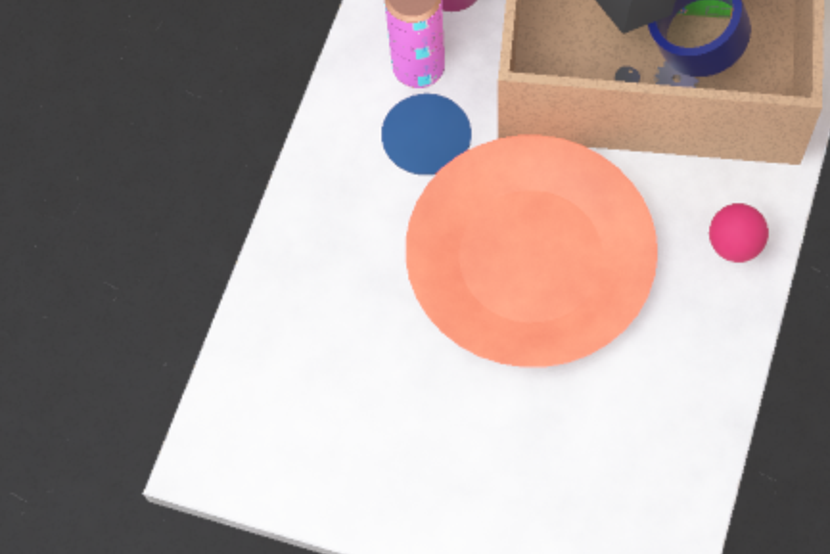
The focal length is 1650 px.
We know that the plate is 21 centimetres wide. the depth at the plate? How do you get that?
Physical size = 21.0 cm (your figure)
Endpoints: (405, 252), (656, 252)
Size in pixels = 656 - 405 = 251 px
Depth = focal length * physical size / size in pixels = 1650 * 21.0 / 251 = 138.0 cm
